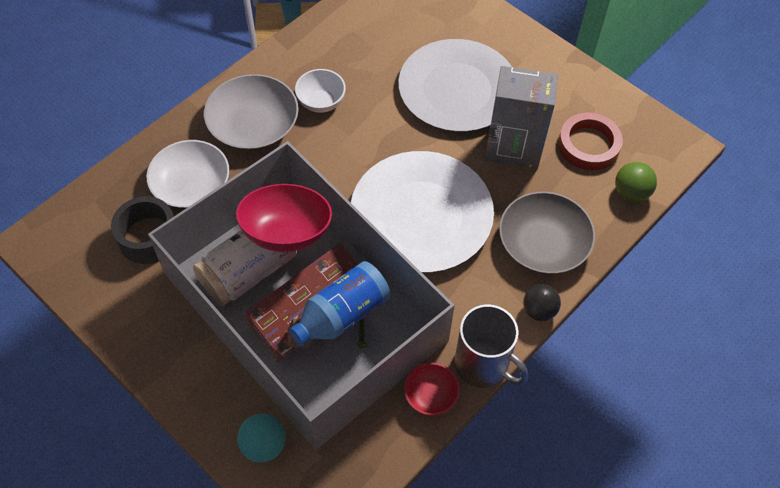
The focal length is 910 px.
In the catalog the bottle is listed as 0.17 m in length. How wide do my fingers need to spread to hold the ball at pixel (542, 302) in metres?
Around 0.06 m

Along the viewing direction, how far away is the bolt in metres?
Around 1.51 m

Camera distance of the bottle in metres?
Around 1.4 m

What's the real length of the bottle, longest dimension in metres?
0.17 m

